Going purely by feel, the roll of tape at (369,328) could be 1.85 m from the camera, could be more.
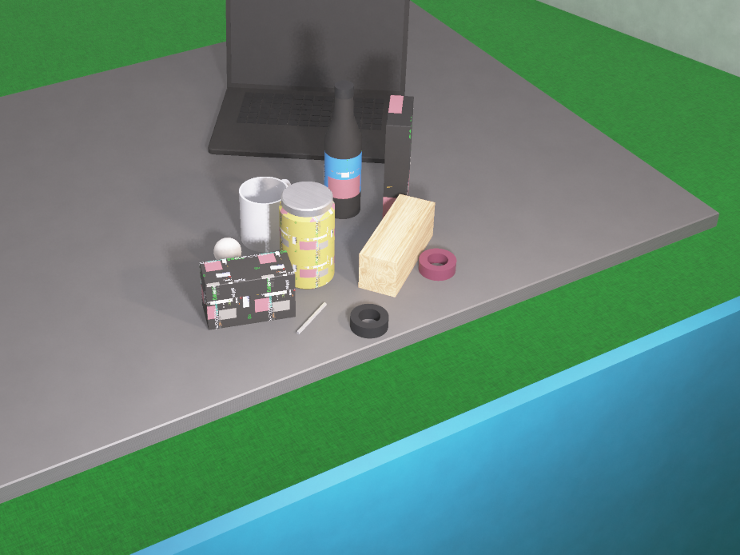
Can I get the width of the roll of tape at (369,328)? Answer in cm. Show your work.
Distance ≈ 170.8 cm
Opposite edges: (350, 321), (387, 321)
Size in the image = 387 − 350 = 37 px
Focal length ≈ 1190 px
Real size = distance × size in the image / focal length = 170.8 × 37 / 1190 = 5.3 cm
